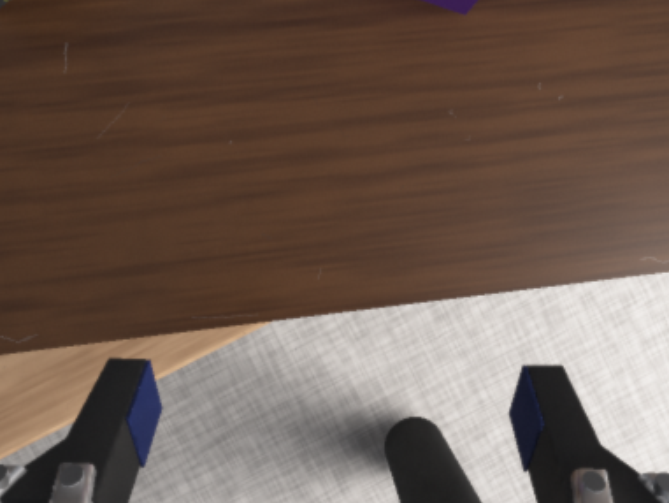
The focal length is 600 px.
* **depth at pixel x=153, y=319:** 246 millimetres
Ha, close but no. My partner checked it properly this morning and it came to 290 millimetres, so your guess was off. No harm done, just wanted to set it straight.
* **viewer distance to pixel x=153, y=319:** 290 millimetres
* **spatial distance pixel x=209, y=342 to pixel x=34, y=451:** 898 millimetres
